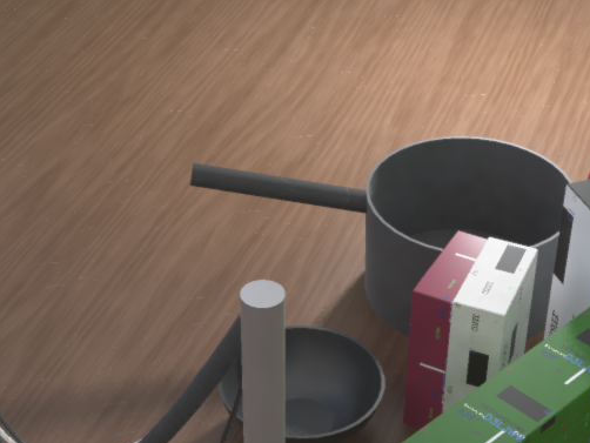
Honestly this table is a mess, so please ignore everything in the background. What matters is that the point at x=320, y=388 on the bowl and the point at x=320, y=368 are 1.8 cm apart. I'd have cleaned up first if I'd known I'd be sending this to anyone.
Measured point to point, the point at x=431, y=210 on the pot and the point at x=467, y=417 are 49 cm apart.
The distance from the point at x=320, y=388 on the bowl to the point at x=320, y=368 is 1.8 cm.
